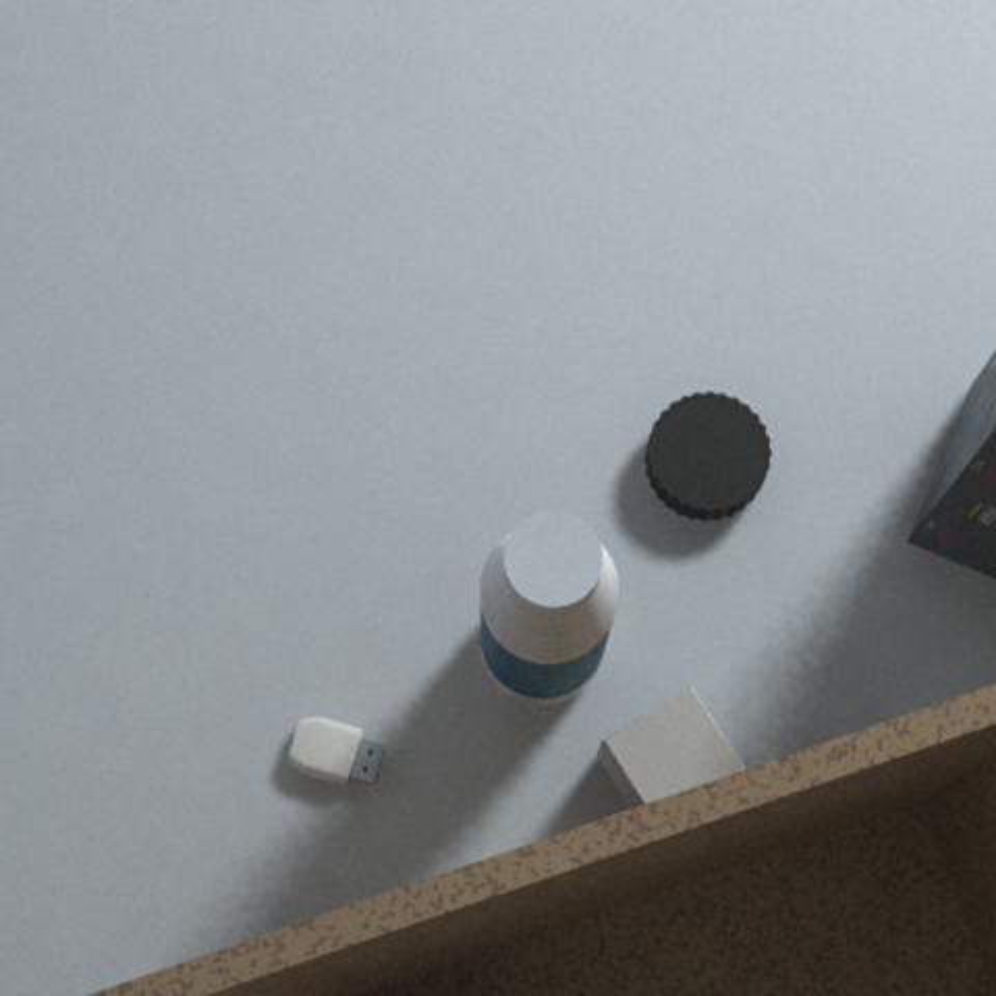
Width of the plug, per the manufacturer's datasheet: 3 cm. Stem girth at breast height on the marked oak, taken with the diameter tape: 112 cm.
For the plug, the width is 3 cm.
